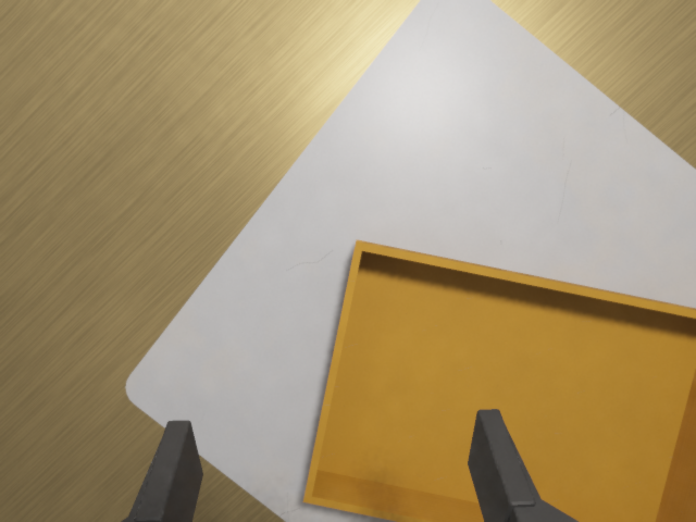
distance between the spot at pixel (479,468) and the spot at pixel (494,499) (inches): 0.5
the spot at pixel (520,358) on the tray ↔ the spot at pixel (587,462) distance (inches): 3.2
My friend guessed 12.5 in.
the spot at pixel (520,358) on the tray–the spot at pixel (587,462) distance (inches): 3.2
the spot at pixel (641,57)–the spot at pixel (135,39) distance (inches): 12.3
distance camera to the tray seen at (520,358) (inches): 12.5
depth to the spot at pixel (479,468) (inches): 5.6
